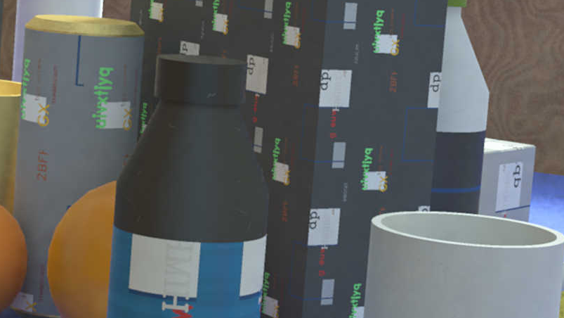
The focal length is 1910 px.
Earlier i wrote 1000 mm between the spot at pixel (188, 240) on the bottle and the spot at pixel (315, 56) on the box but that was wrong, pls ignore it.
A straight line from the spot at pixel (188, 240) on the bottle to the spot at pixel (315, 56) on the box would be 180 mm long.
